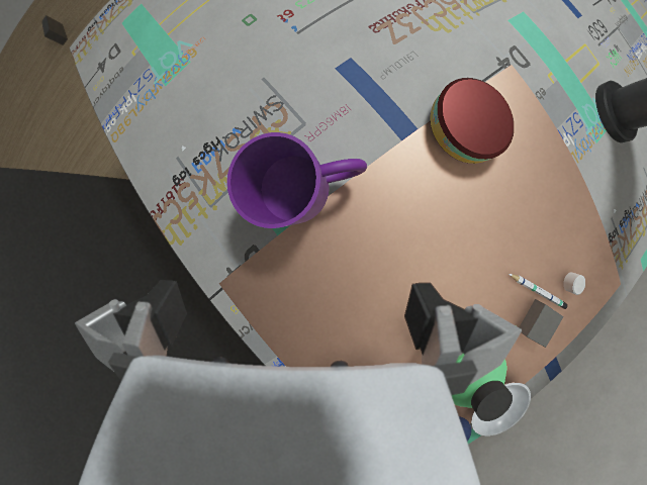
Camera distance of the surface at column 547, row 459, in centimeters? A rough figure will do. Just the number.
36

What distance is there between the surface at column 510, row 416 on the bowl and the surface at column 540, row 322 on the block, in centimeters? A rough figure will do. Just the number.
15

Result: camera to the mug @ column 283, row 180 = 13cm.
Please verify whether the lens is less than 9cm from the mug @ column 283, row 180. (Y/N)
N

